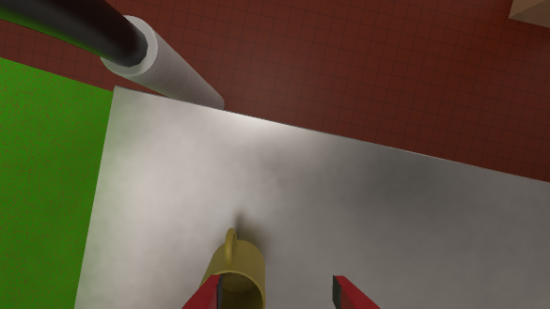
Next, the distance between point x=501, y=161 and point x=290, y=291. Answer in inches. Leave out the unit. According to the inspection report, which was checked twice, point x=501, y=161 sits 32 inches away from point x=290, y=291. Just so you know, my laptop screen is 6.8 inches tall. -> 32
